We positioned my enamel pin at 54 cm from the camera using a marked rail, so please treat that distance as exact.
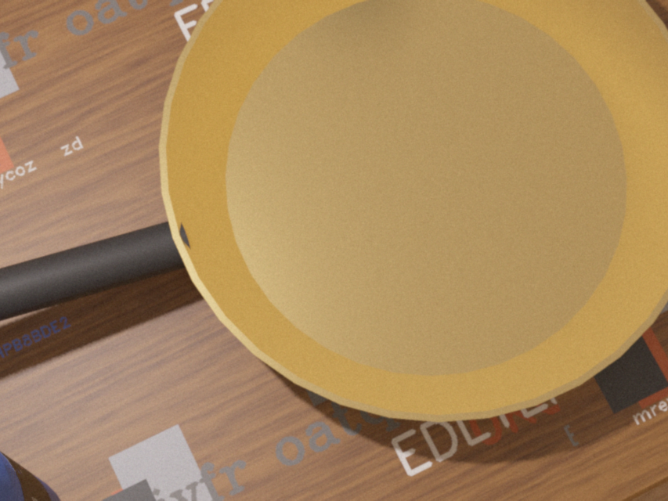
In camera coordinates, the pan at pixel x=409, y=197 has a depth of 70 cm.
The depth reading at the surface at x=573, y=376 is 64 cm.
